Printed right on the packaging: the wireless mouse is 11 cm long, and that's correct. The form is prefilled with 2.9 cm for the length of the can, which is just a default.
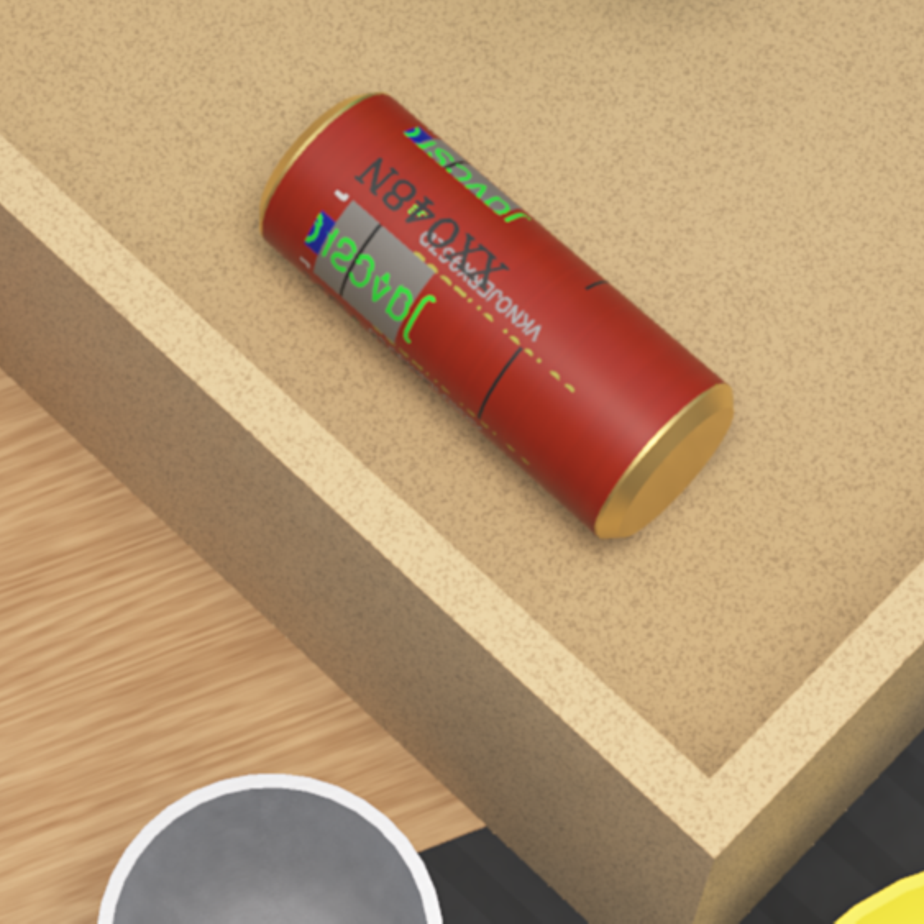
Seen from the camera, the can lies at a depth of 89.2 cm.
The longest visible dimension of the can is 13.9 cm.
